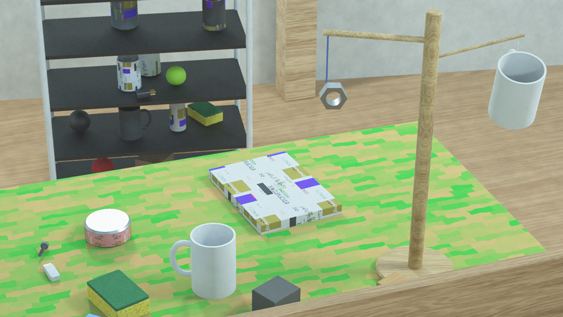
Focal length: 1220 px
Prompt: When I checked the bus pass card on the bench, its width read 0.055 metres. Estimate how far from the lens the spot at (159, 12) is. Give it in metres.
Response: 4.62

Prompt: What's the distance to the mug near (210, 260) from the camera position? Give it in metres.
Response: 2.04

